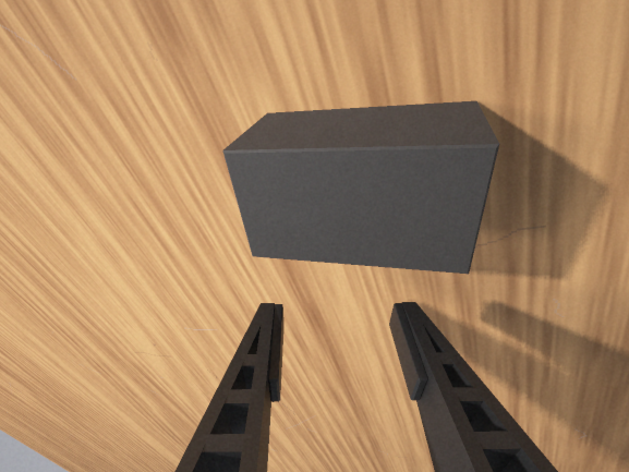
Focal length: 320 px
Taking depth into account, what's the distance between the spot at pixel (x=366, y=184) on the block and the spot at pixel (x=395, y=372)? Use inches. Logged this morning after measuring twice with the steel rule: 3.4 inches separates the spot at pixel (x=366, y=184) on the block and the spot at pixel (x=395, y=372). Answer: That's given as 3.4 inches.
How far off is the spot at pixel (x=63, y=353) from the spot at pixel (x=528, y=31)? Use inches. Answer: It comes to 9.6 inches.
